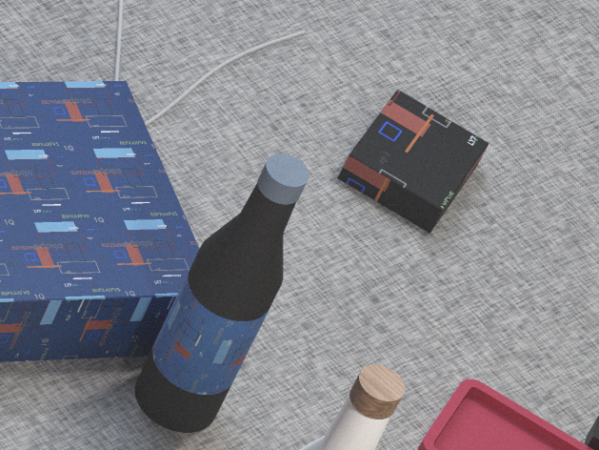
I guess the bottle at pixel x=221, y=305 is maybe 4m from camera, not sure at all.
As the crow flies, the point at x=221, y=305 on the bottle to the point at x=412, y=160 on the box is 0.4m.
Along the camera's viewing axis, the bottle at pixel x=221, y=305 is 3.1m out.
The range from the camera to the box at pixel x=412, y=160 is 3.5m.
